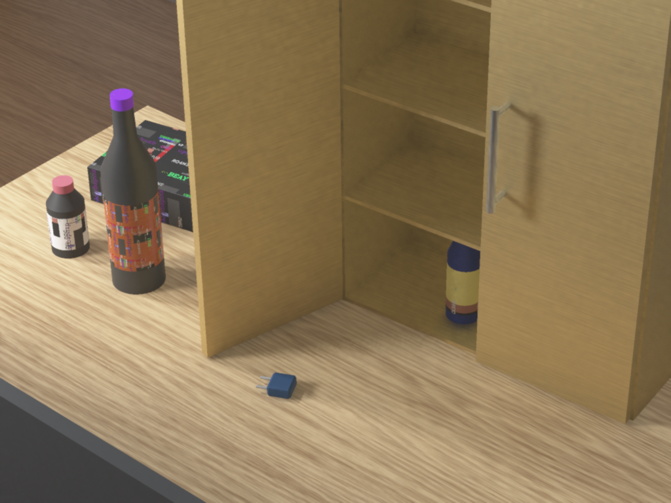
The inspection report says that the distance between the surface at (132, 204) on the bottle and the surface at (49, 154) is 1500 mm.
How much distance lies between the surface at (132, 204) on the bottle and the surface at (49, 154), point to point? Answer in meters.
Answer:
1.5
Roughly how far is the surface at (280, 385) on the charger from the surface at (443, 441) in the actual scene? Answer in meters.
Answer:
0.2
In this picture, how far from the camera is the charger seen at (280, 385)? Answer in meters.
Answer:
2.02
